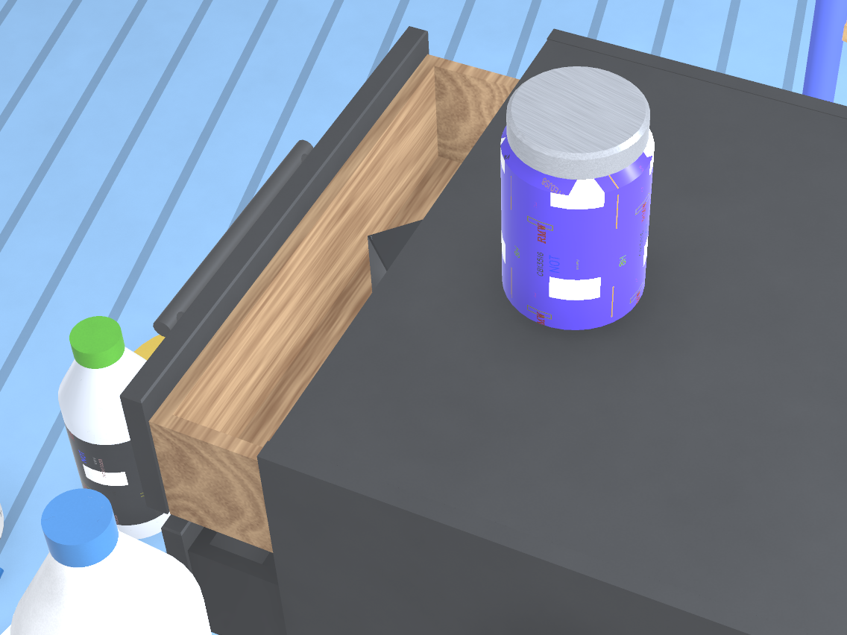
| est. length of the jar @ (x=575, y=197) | 12.1 cm |
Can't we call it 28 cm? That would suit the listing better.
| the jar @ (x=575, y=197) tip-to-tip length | 12.1 cm |
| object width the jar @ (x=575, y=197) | 6.6 cm |
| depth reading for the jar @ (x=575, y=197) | 77.1 cm |
